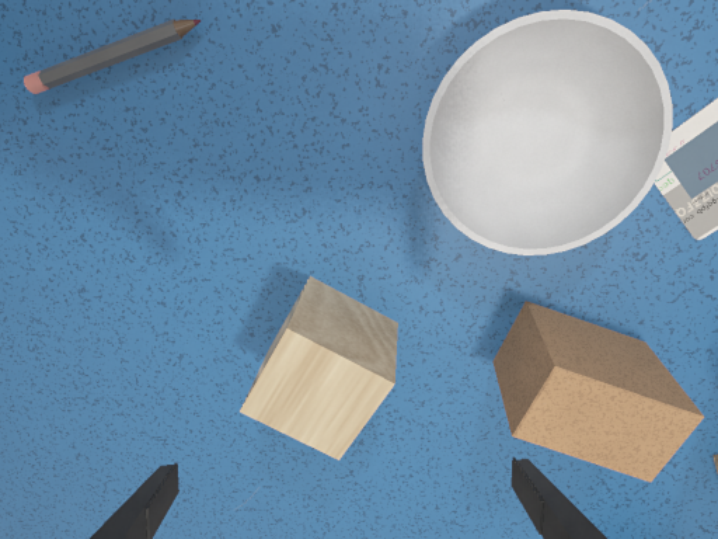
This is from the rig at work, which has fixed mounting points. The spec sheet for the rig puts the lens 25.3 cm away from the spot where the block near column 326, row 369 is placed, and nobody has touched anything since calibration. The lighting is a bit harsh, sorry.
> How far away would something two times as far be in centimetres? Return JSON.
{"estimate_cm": 50.6}
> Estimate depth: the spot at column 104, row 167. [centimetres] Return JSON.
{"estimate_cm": 28.6}
